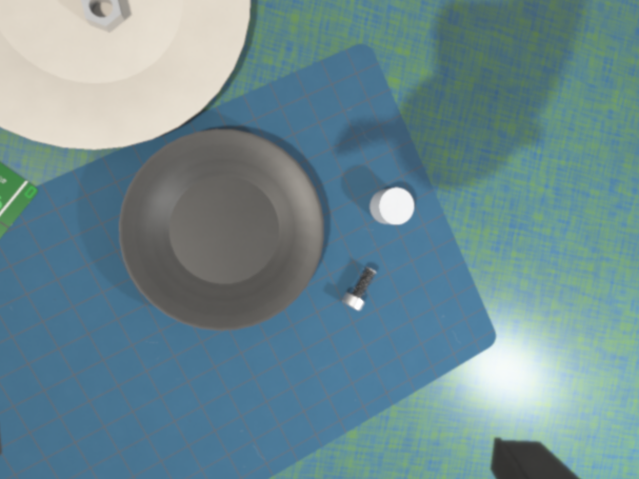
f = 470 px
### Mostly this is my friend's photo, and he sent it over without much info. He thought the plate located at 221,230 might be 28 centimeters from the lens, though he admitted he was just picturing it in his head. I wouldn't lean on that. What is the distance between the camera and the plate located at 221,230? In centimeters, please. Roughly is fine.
approx. 39 centimeters

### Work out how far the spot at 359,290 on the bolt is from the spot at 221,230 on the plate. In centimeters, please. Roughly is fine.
approx. 13 centimeters

